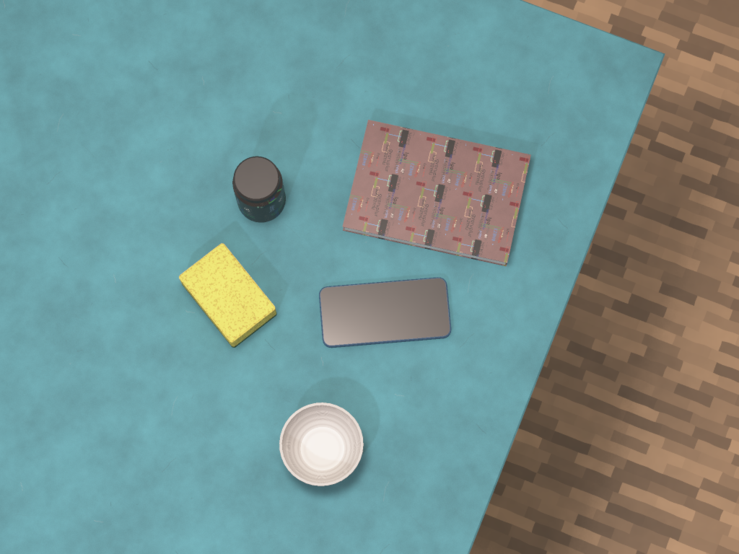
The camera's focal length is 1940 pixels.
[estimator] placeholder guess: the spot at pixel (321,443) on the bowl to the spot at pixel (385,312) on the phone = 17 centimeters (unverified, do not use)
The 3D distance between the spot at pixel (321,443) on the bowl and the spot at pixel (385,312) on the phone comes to 18 centimeters.
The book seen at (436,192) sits 242 centimeters from the camera.
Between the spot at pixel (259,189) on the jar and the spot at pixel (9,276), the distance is 34 centimeters.
